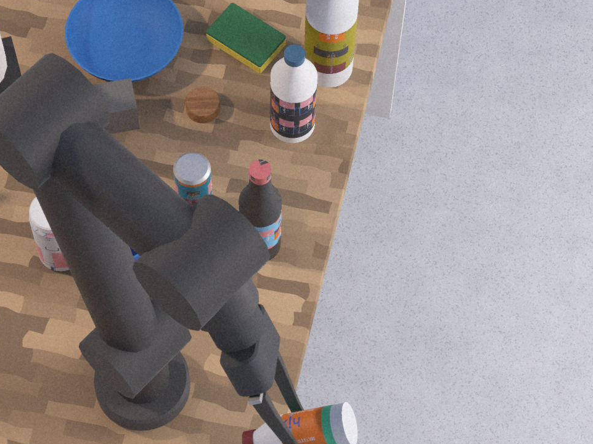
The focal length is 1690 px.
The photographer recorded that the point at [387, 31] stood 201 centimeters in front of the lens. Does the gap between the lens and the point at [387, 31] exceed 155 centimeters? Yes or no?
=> yes
